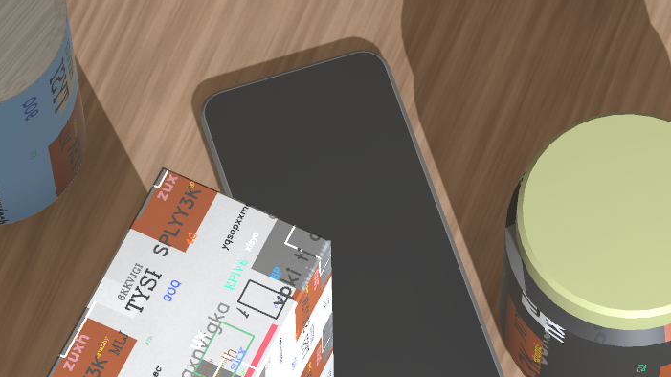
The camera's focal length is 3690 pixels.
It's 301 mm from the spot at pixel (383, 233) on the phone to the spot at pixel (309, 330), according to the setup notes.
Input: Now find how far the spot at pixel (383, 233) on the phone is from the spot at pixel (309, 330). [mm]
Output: 301 mm.
